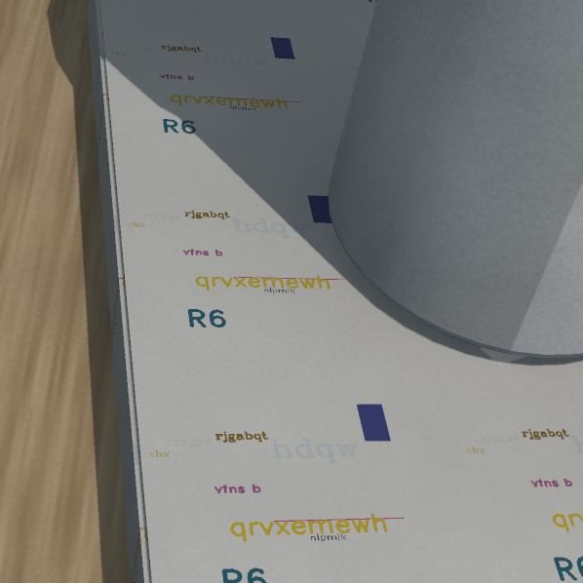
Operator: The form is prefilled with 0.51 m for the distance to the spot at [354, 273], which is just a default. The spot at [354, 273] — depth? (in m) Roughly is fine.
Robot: ~0.27 m
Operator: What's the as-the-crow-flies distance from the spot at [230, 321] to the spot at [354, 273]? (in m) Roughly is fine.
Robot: ~0.03 m
